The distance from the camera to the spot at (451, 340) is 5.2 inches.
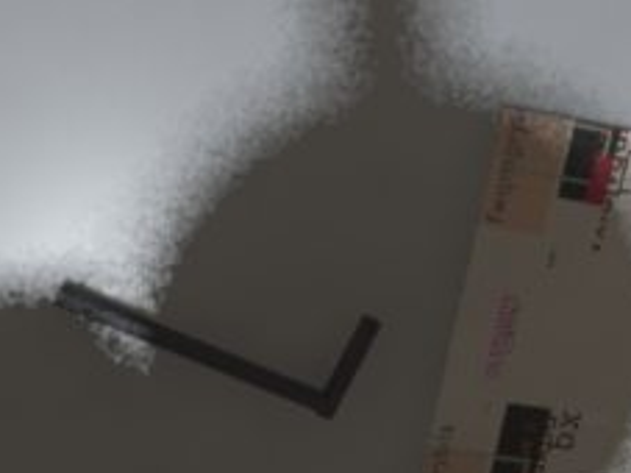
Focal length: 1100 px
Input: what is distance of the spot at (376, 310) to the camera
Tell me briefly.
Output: The scene depth at the spot at (376, 310) is 5.2 inches.
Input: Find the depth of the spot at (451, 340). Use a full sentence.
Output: Measured from the camera, the spot at (451, 340) is 5.2 inches away.
